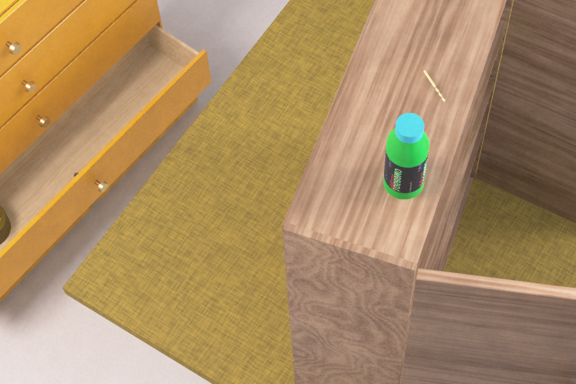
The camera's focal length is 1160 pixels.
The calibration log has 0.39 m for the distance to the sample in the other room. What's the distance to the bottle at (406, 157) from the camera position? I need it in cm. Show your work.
Real size ≈ 4.5 cm
Edge pixels: (385, 153), (427, 158)
Size in the image = √((427 − 385)² + (158 − 153)²) = 42 px
Depth = focal length × real size ÷ size in the image = 1160 × 4.5 ÷ 42 = 124.3 cm
